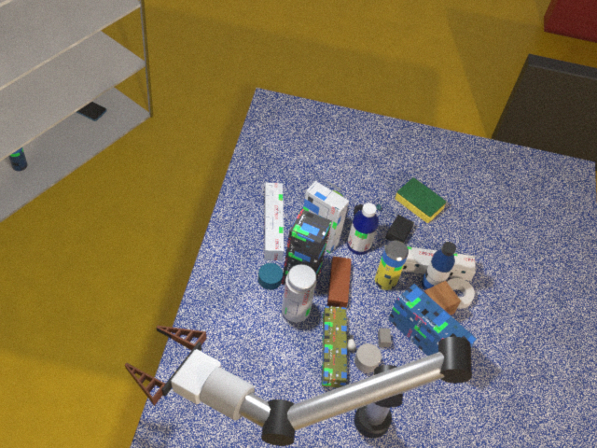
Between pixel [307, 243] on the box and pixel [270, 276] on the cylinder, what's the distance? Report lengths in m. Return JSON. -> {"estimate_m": 0.18}
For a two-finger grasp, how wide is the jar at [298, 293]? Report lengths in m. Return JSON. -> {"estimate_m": 0.06}
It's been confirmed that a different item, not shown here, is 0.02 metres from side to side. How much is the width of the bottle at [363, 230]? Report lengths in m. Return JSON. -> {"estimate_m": 0.06}
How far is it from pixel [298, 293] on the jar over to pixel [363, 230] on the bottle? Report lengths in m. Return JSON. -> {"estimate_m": 0.25}
